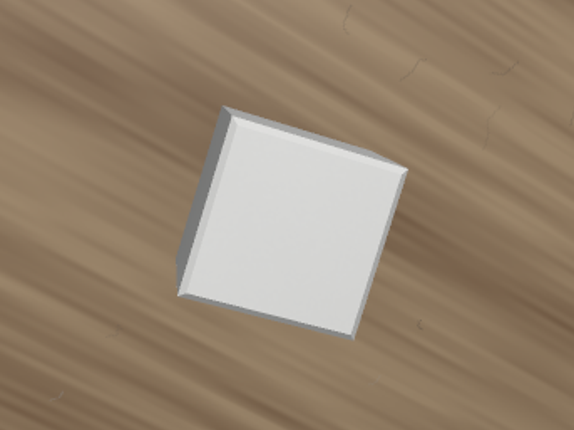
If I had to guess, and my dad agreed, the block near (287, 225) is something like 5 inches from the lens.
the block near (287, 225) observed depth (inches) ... 5.7
